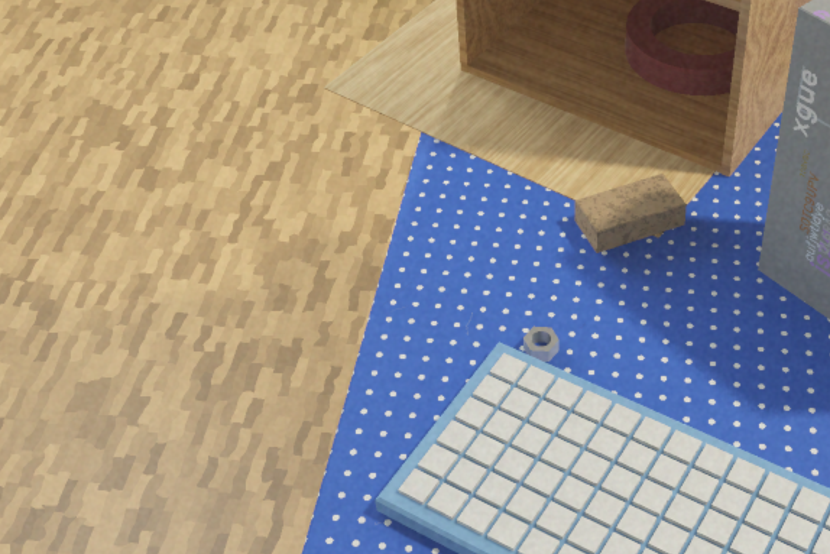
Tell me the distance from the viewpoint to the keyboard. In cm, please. 65.8
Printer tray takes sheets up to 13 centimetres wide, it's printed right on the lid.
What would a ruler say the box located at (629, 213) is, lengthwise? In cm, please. 7
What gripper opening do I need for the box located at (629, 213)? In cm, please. 3.9
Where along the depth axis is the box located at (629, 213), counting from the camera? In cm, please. 83.5
